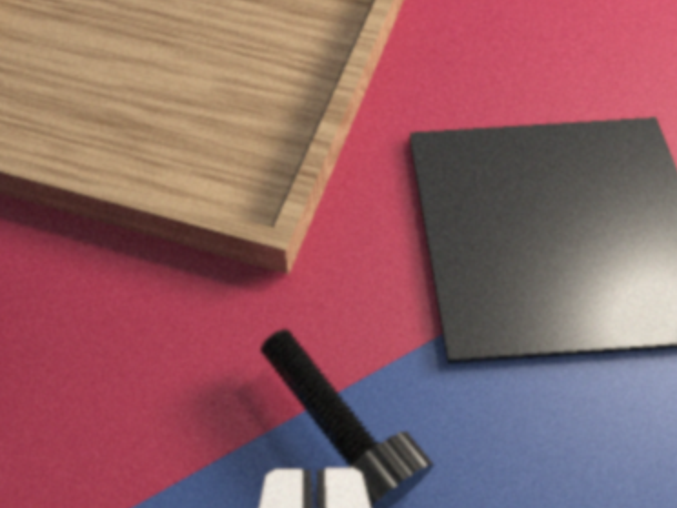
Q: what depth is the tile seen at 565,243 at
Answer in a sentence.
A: The tile seen at 565,243 sits about 251 millimetres away.
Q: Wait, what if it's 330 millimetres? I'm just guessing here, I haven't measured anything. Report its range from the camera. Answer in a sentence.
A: It's 251 millimetres away.
